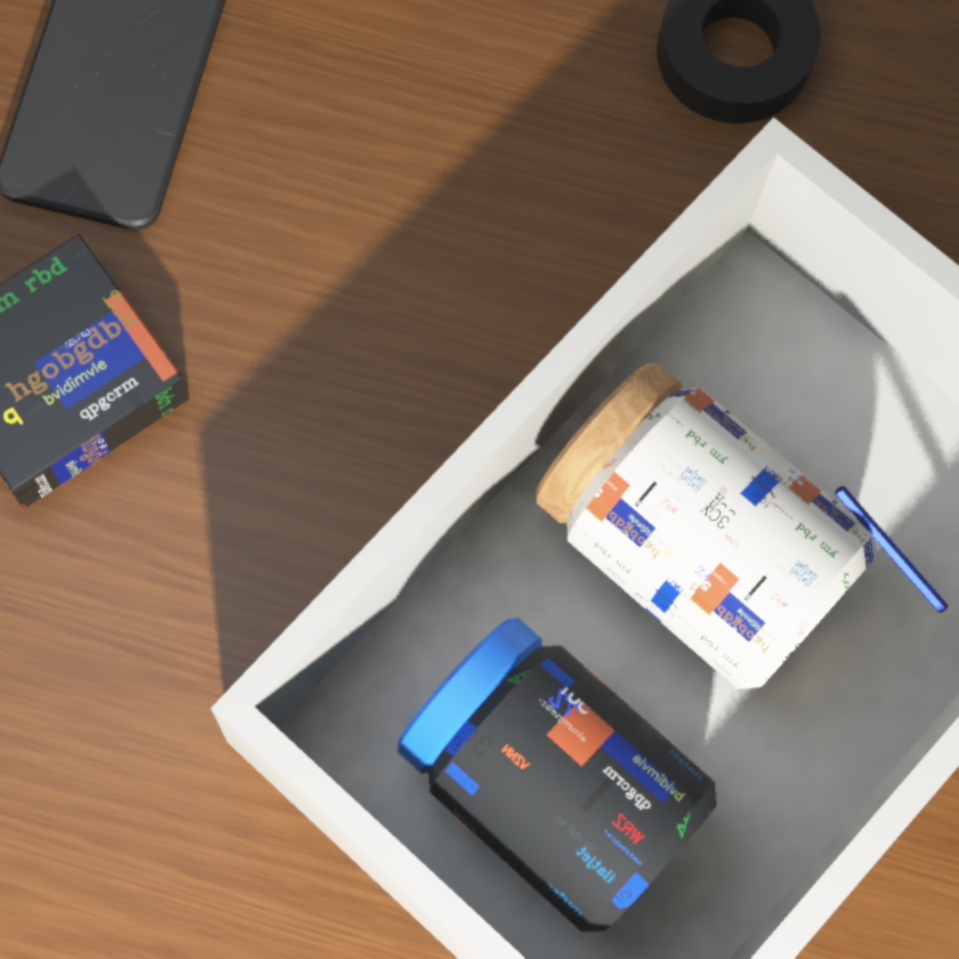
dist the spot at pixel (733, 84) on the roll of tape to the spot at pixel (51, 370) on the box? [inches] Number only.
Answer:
11.6
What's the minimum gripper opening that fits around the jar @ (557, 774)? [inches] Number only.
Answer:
2.7
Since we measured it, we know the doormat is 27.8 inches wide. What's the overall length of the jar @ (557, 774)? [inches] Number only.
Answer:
3.8
